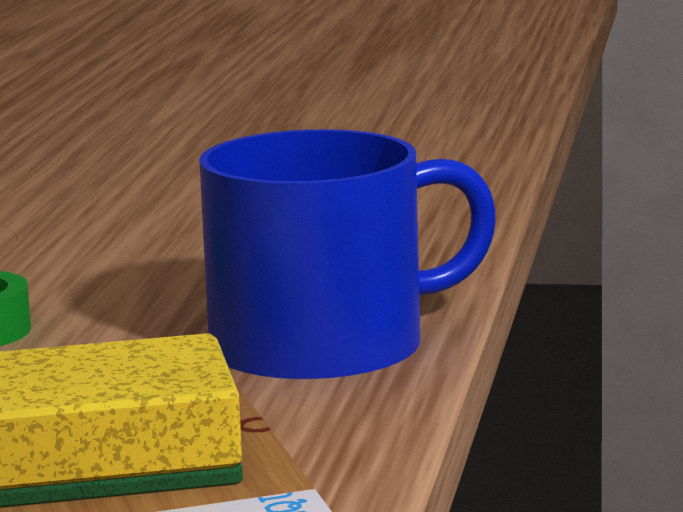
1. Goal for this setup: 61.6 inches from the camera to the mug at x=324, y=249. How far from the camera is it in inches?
33.1 inches
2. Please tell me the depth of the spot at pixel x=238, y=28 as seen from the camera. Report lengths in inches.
59.9 inches
